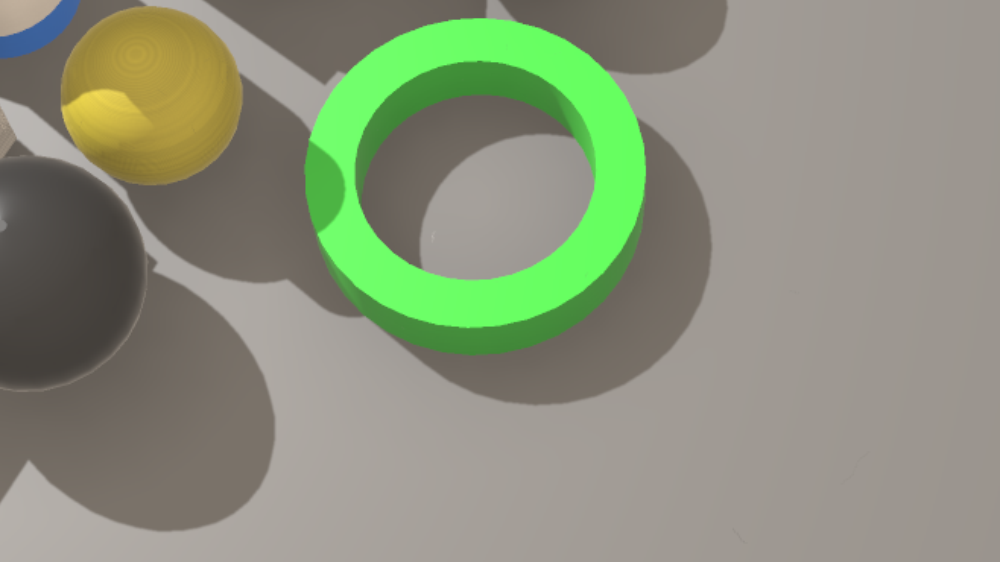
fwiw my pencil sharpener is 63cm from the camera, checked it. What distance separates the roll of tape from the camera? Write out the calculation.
Real span ≈ 10.6 cm
Opposite edges: (306, 186), (645, 186)
Span in pixels = 645 - 306 = 339 px
Focal length ≈ 2370 px
Distance = focal length · real span / span in pixels = 2370 · 10.6 / 339 = 74.1 cm
